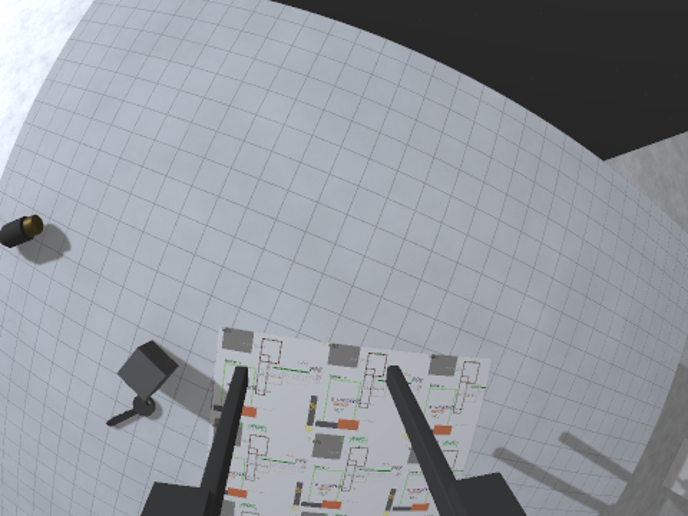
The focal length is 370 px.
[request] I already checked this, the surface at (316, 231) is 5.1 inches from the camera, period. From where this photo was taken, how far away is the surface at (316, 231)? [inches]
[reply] 5.1
